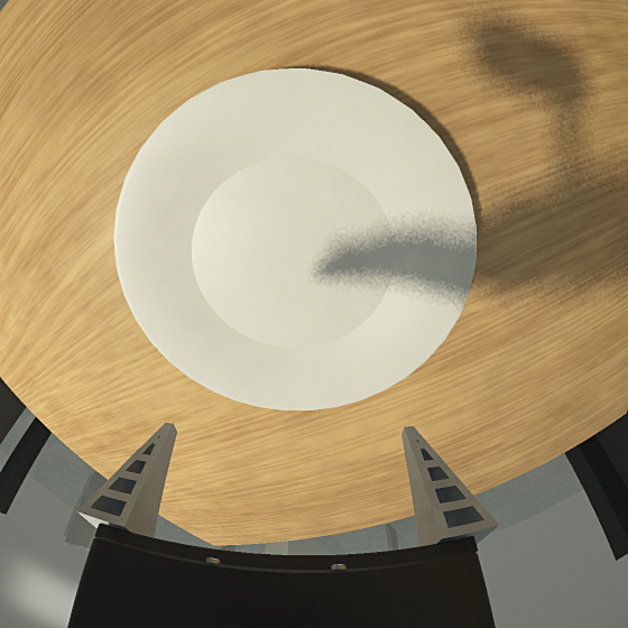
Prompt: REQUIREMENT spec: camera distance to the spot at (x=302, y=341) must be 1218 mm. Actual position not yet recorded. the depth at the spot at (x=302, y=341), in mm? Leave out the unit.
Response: 232

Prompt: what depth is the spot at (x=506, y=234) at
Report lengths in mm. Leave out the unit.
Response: 192

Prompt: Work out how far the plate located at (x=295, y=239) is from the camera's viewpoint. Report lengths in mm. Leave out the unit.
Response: 193

